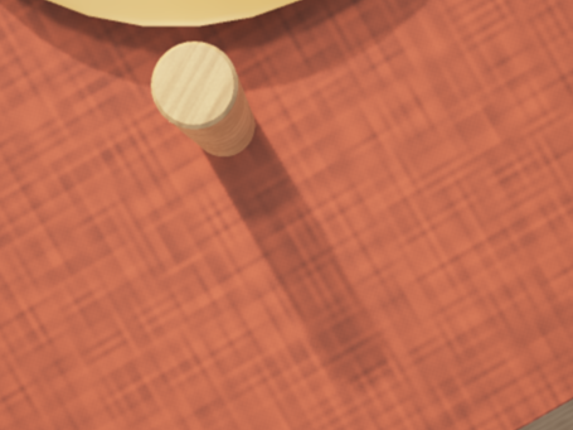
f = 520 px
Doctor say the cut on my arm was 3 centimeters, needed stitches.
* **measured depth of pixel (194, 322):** 22.7 centimeters
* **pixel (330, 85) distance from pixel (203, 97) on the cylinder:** 8.2 centimeters
